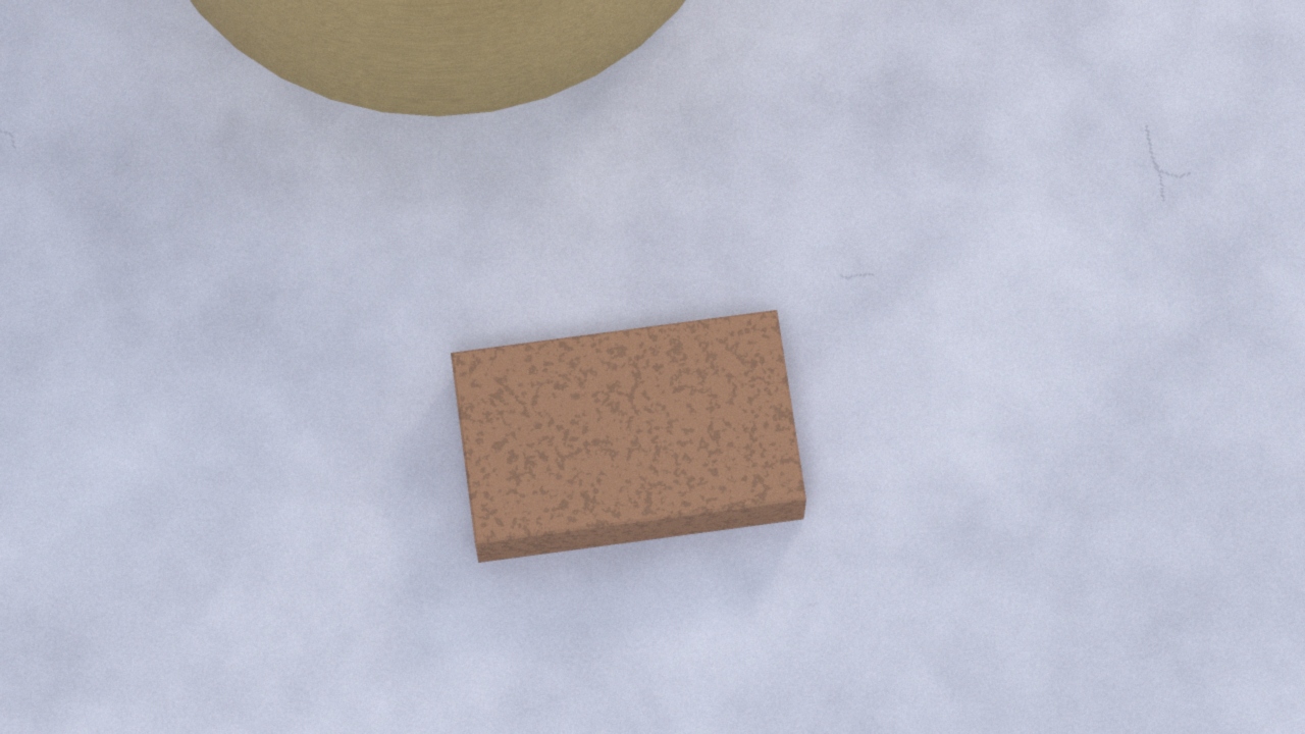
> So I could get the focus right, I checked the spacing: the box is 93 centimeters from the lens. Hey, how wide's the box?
5 centimeters
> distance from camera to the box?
93 centimeters
